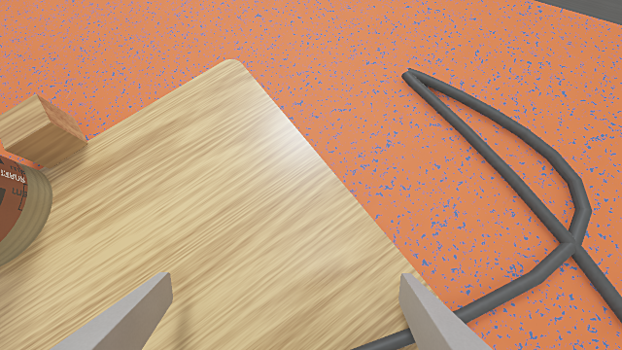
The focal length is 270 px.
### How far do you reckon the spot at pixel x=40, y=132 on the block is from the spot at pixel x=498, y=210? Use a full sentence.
Measured point to point, the spot at pixel x=40, y=132 on the block and the spot at pixel x=498, y=210 are 258 millimetres apart.

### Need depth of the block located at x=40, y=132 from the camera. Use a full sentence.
The block located at x=40, y=132 has a depth from the camera of 157 millimetres.

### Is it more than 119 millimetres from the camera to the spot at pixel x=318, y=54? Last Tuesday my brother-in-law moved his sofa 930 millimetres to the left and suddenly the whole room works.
yes

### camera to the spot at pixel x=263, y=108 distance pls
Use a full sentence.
The scene depth at the spot at pixel x=263, y=108 is 181 millimetres.

